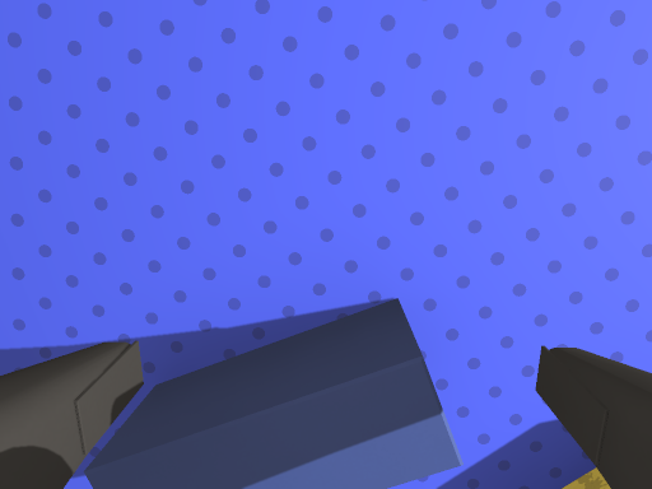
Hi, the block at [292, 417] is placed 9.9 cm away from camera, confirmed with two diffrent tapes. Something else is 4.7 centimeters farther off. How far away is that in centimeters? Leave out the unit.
14.6

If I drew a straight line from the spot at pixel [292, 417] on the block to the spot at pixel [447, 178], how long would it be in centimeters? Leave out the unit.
8.4

